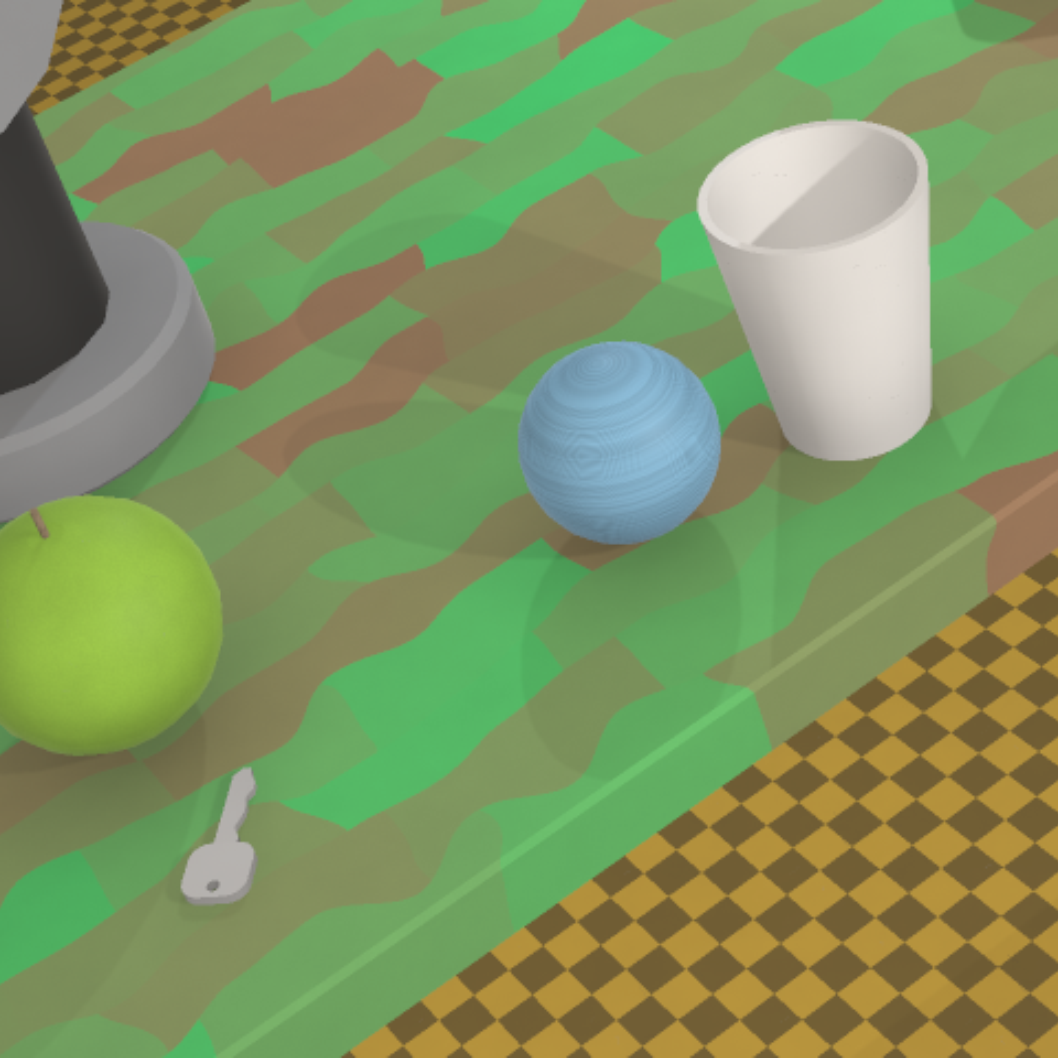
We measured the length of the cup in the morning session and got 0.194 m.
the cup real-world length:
0.194 m
